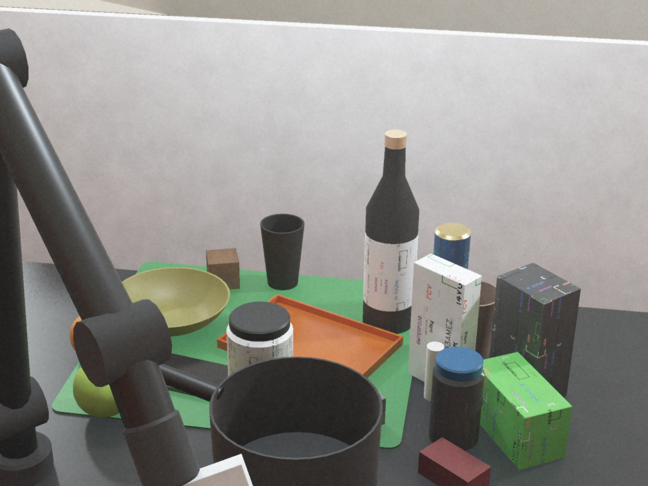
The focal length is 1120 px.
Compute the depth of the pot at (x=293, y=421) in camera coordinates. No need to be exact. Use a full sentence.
The pot at (x=293, y=421) has a depth from the camera of 56 inches.
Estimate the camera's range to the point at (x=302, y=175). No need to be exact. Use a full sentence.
In camera coordinates, the point at (x=302, y=175) has a depth of 80 inches.
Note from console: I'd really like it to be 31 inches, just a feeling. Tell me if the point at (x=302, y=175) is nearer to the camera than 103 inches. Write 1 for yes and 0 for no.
1
